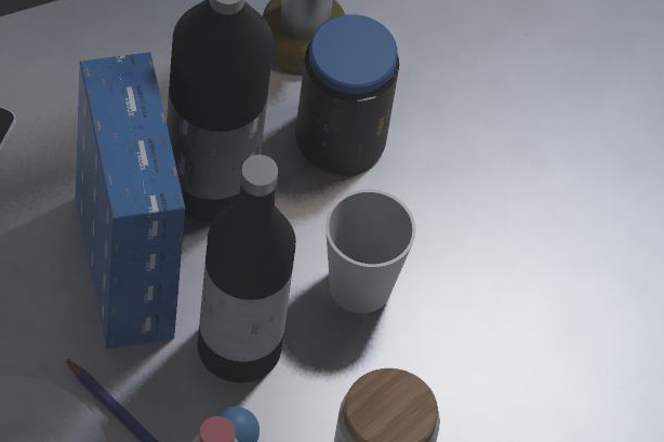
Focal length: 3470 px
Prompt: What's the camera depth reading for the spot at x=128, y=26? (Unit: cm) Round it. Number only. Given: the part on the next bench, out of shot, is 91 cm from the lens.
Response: 330

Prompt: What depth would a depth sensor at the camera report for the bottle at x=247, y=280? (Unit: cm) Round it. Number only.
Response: 296

